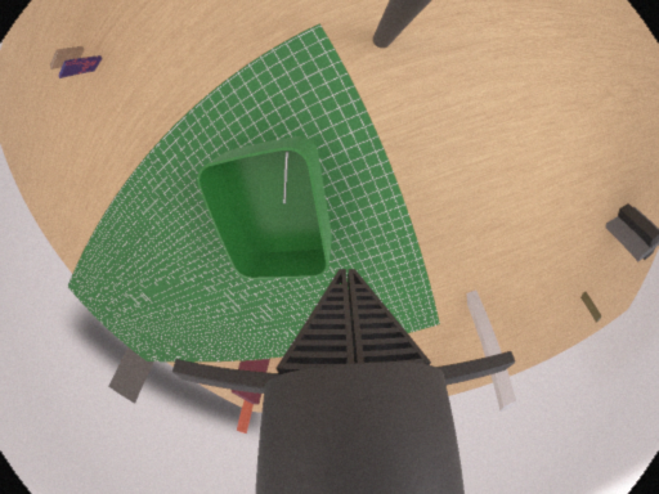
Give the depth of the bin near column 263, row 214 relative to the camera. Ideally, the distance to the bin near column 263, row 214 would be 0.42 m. 0.375 m.
